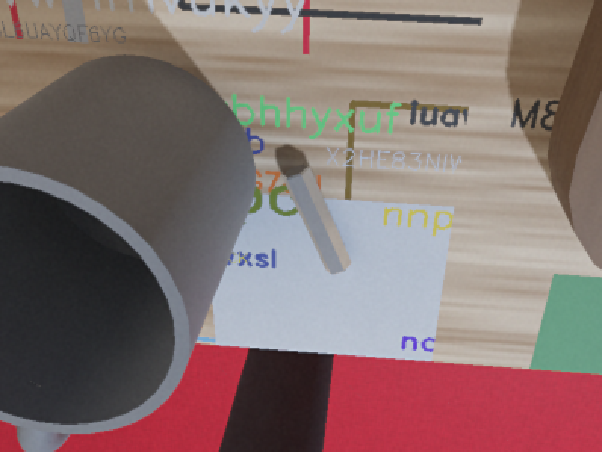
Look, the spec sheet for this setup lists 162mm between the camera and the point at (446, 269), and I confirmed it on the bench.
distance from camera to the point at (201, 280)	111mm
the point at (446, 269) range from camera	162mm
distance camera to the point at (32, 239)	150mm
